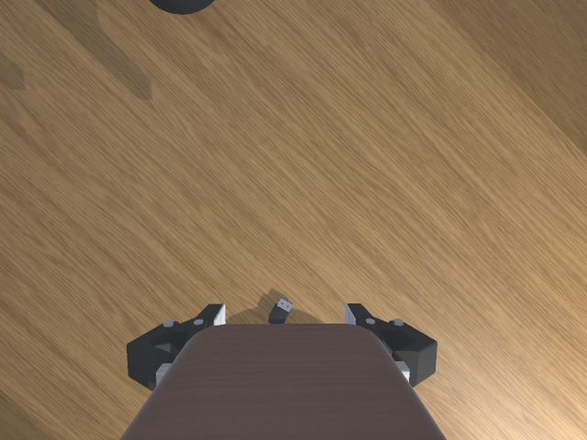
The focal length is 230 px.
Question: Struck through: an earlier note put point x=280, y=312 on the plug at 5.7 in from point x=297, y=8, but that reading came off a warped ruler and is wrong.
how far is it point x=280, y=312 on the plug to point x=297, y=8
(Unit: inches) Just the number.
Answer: 11.7

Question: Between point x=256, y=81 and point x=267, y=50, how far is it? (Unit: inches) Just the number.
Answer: 1.2

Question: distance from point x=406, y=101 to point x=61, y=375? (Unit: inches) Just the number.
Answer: 17.9

